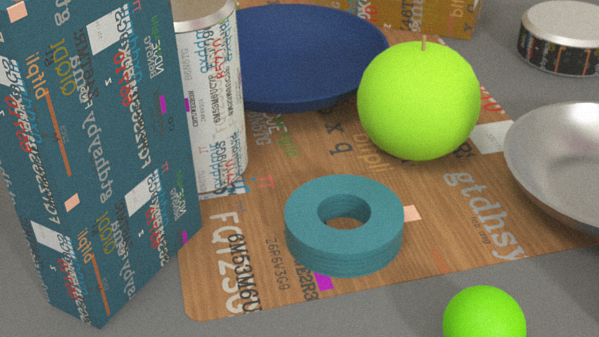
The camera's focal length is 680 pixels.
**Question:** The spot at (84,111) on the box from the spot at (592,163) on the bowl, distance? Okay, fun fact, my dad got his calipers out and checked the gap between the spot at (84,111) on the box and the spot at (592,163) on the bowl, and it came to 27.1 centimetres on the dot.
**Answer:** 27.1 centimetres

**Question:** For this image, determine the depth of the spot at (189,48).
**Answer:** 31 centimetres

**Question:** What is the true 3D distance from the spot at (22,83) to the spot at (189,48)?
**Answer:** 10 centimetres

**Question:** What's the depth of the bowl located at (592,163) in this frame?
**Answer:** 37.4 centimetres

